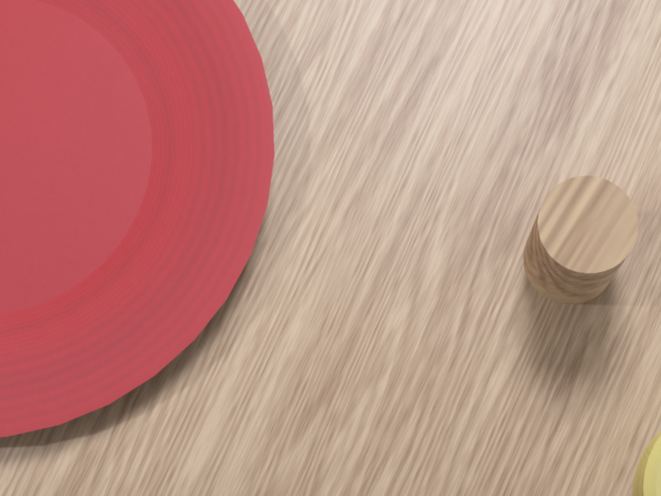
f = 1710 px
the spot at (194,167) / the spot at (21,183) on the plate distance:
0.07 m
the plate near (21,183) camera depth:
0.7 m
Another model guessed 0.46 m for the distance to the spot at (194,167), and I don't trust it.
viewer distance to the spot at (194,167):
0.7 m
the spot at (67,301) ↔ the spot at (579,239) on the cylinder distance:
0.21 m
